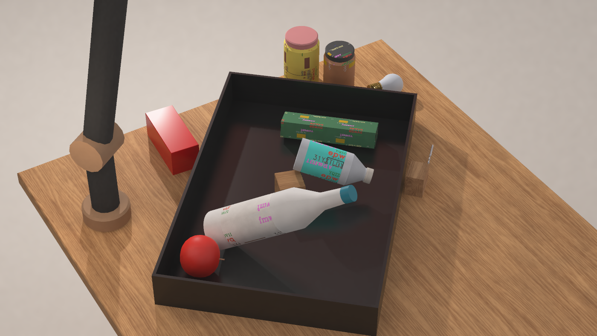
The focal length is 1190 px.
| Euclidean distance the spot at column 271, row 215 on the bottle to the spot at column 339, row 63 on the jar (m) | 0.51 |
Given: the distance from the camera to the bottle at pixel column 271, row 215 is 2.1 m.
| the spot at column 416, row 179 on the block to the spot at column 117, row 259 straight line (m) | 0.59 |
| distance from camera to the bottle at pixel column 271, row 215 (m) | 2.1 |
